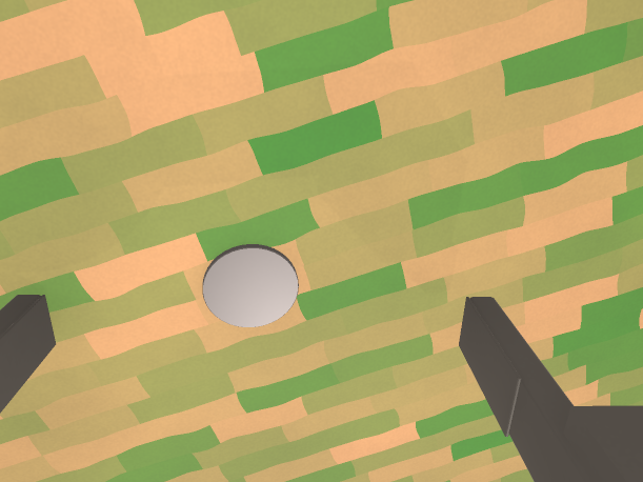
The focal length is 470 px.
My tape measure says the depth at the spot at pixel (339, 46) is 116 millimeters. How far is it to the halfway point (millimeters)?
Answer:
58
